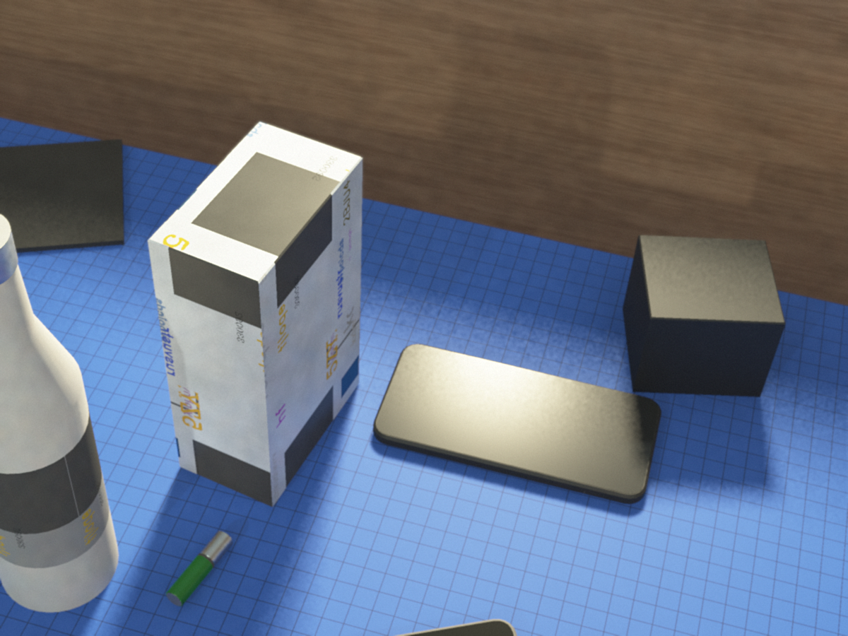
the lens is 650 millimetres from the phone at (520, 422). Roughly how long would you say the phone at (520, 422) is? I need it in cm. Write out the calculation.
Depth ≈ 65.0 cm (your figure)
Edges: (385, 389), (653, 454)
Apparent size = √((653 - 385)² + (454 - 389)²) = 276 px
Focal length ≈ 1340 px
Actual size = depth · apparent size / focal length = 65.0 · 276 / 1340 = 13.4 cm
